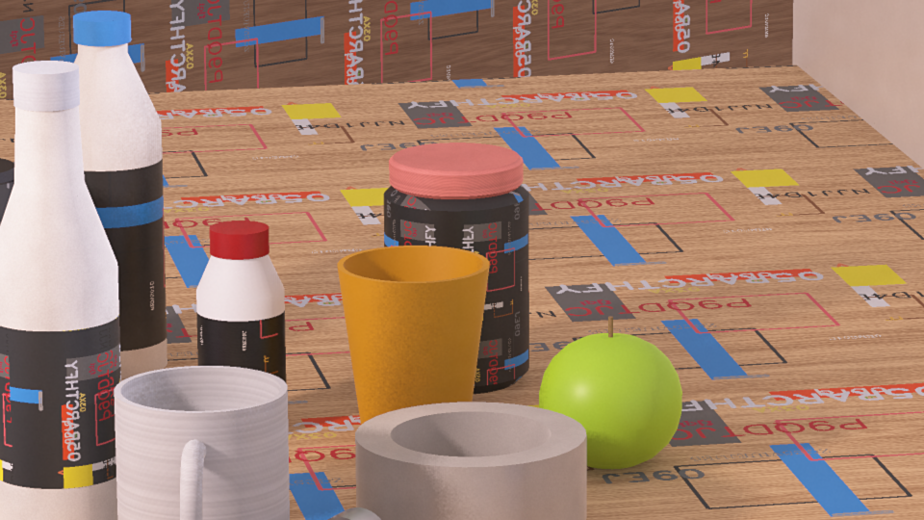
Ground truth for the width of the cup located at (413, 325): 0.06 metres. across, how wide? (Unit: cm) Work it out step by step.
Real span ≈ 6.0 cm (your figure)
No estimate is needed, so the answer is 6.0 cm.
